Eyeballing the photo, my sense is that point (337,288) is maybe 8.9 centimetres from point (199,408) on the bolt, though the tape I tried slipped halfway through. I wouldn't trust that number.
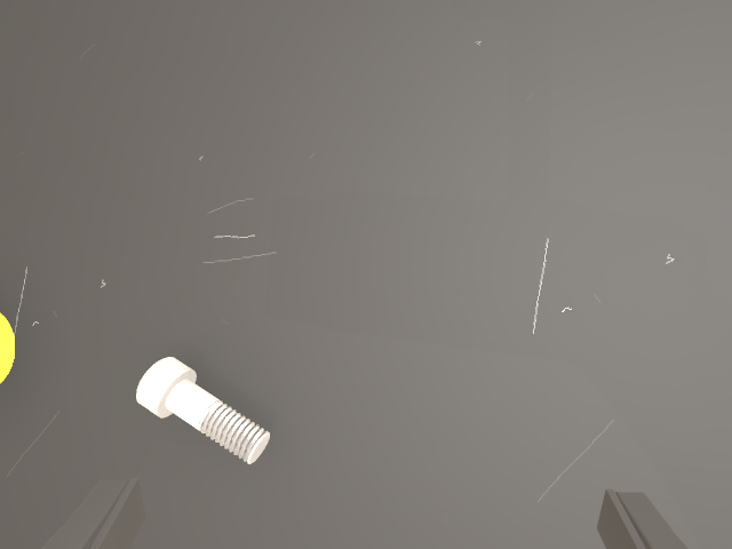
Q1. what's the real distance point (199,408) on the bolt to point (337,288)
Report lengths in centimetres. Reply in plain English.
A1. I get 8 centimetres.

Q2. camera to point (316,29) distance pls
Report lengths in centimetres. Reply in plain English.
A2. Approximately 25.4 centimetres.

